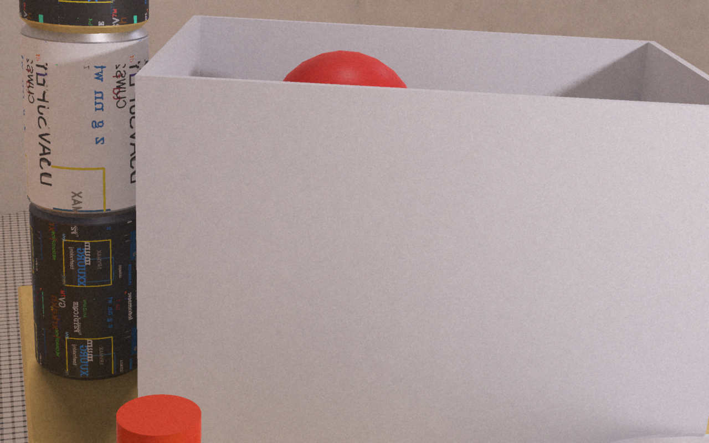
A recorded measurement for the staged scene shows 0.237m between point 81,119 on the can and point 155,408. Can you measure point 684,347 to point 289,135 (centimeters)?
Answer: 19.6 cm
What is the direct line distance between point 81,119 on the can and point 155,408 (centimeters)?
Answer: 23.7 cm
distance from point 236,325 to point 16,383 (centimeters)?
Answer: 169.1 cm
